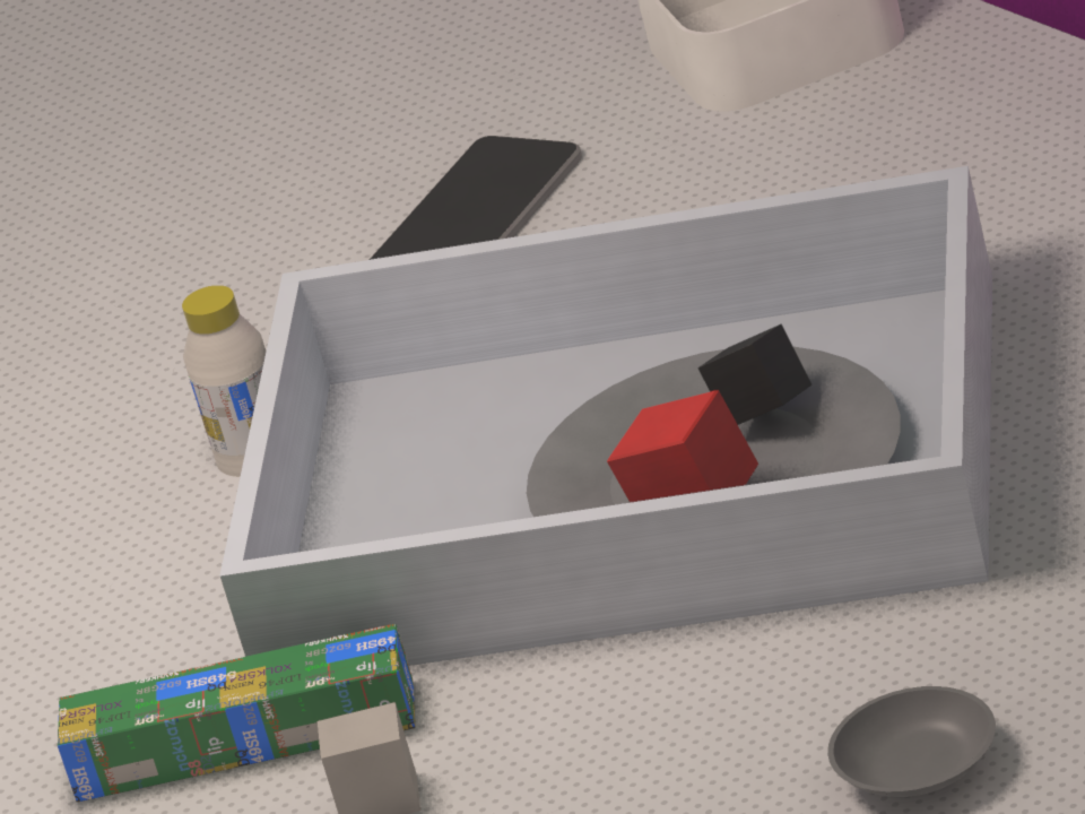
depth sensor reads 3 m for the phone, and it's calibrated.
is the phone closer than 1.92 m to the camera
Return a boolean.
False

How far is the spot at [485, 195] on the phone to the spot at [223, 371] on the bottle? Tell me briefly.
I get 0.25 m.

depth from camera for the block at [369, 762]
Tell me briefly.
It's 2.55 m away.

